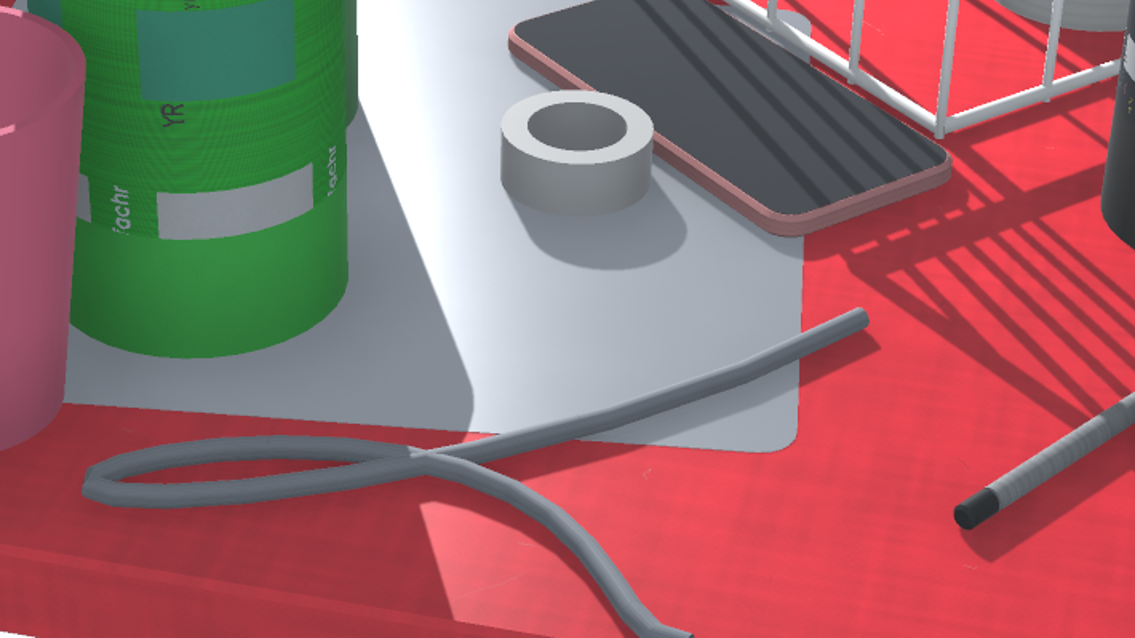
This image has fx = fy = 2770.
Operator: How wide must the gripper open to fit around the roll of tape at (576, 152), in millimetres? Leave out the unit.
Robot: 47
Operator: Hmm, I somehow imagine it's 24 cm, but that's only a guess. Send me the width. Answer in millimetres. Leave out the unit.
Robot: 47
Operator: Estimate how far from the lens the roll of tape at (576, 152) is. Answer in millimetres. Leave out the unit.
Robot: 868
